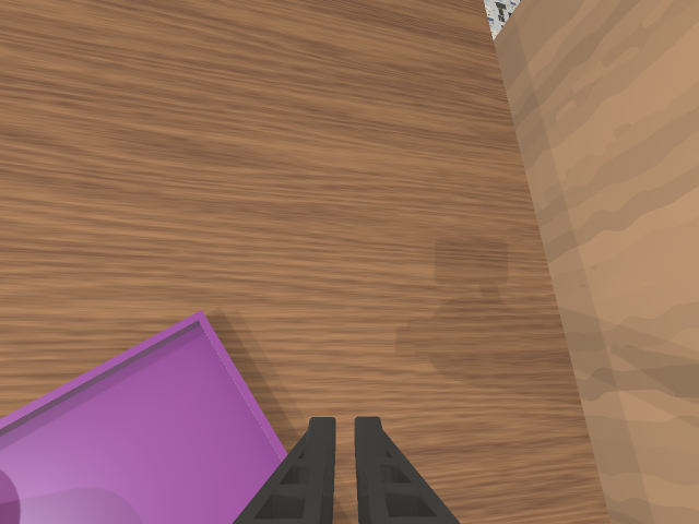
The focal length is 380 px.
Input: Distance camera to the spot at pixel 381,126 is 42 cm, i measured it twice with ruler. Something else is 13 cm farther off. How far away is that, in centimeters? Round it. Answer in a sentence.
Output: That would be 55 cm.
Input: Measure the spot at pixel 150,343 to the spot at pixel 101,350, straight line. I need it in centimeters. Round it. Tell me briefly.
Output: 4 cm
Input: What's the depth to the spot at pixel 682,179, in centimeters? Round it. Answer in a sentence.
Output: The depth is 44 cm.
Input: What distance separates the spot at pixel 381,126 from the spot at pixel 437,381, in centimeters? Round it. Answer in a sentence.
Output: I get 27 cm.
